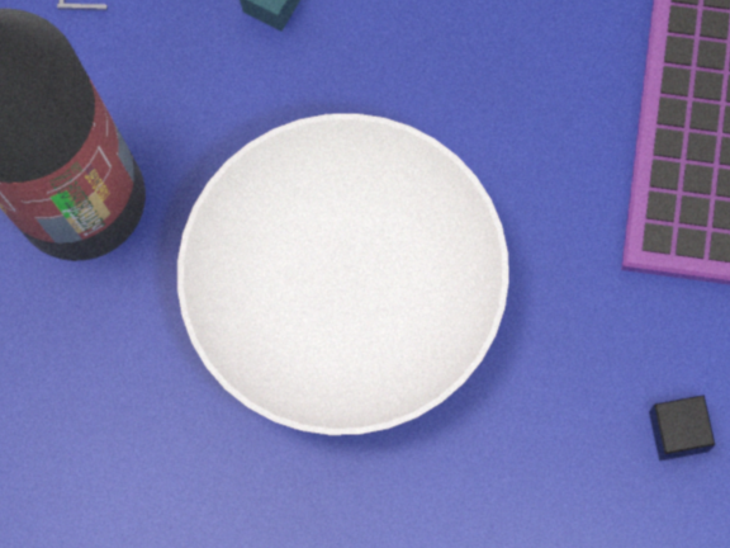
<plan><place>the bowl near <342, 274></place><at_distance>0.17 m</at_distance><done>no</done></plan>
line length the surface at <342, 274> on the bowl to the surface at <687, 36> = 0.244 m
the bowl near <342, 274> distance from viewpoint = 0.997 m
